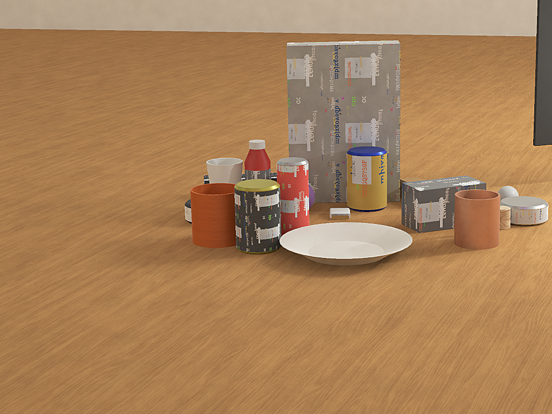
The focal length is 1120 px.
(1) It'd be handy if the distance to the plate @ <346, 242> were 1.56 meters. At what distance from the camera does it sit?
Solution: 1.85 meters
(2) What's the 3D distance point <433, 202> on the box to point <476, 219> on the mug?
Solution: 0.13 meters
